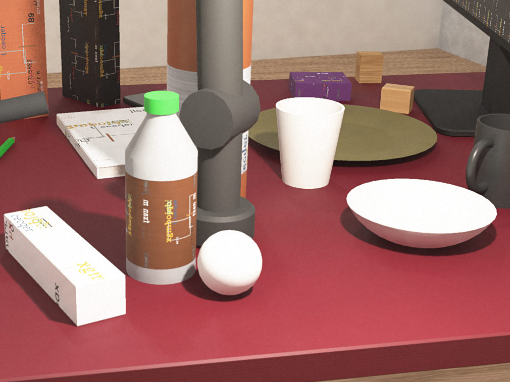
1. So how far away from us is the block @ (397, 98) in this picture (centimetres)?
136.4 cm
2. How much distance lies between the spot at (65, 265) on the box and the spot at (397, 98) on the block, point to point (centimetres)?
73.3 cm
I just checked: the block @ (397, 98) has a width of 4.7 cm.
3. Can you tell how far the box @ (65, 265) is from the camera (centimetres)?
79.3 cm
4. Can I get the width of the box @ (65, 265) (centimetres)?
5.6 cm
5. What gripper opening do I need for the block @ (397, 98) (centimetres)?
4.7 cm
